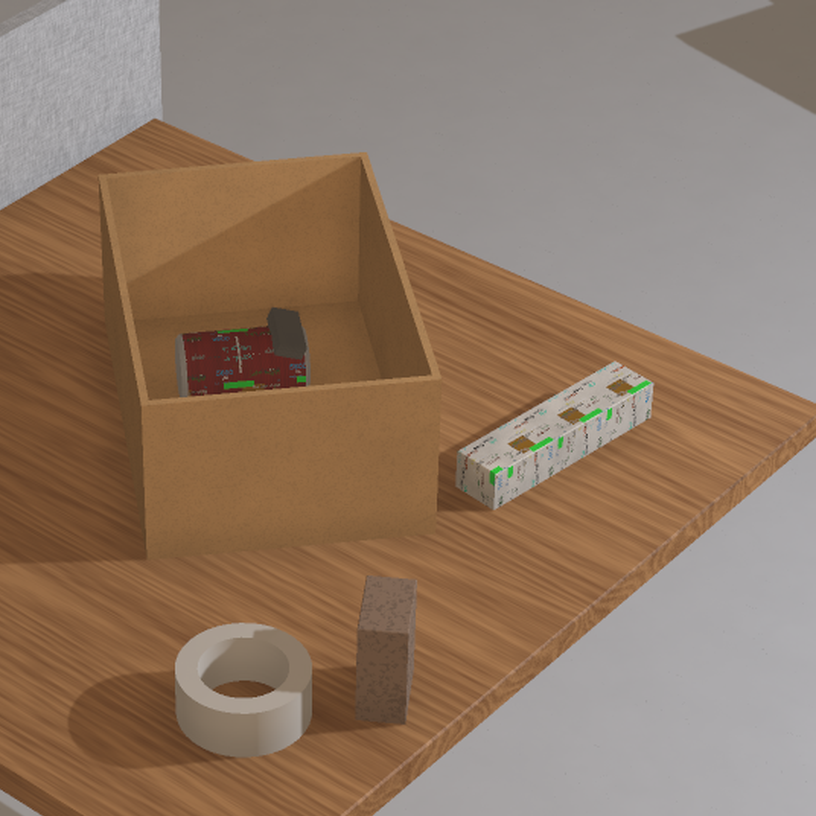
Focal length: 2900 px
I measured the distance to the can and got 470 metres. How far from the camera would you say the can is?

Roughly 2.72 metres. The 470 metres figure must have the wrong number or unit.

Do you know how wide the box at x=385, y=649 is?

0.05 metres

